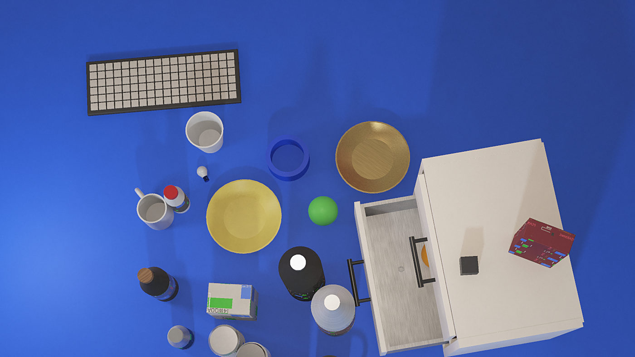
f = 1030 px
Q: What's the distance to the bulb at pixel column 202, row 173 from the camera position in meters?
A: 2.33m
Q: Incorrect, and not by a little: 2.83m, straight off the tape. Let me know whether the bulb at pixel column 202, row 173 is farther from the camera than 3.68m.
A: no
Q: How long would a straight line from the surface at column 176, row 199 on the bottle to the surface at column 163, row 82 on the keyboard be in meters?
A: 0.38m
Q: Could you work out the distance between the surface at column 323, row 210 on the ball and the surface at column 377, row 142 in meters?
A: 0.27m
